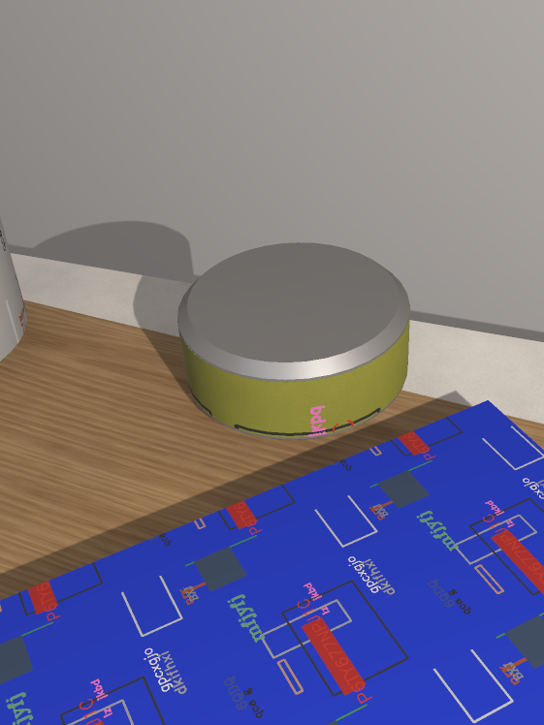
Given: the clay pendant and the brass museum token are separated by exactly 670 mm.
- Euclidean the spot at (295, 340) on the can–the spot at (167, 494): 67 mm
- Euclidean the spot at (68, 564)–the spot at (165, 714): 71 mm
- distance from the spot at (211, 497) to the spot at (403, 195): 398 mm
